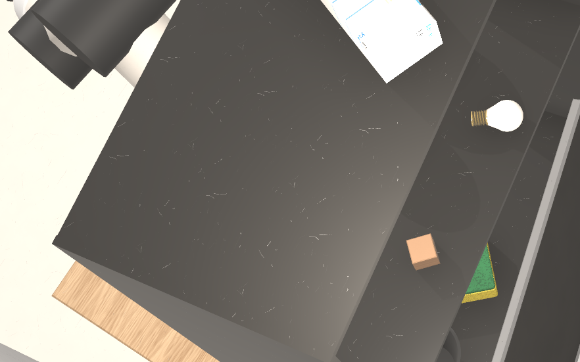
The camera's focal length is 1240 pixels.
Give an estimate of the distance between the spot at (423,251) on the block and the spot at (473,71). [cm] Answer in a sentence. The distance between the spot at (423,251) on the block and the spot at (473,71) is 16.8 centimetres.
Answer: The straight-line distance between the spot at (423,251) on the block and the spot at (473,71) is 16.8 centimetres.
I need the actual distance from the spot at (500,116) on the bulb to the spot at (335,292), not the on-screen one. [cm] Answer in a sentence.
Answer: As the crow flies, the spot at (500,116) on the bulb to the spot at (335,292) is 32.6 centimetres.
